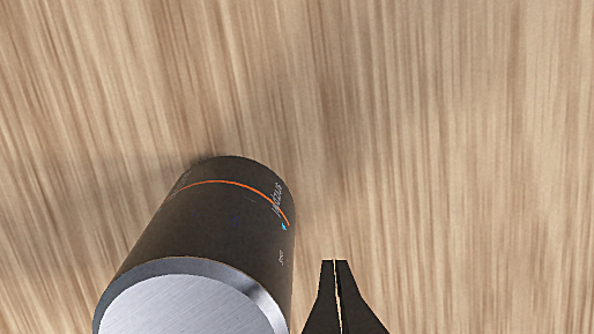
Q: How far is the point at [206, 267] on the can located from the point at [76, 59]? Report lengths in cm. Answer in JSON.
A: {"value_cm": 14.8}
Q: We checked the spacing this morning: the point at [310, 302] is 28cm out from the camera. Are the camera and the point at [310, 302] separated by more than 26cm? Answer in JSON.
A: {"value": true}
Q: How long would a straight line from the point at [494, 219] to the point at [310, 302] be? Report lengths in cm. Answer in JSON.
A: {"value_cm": 11.6}
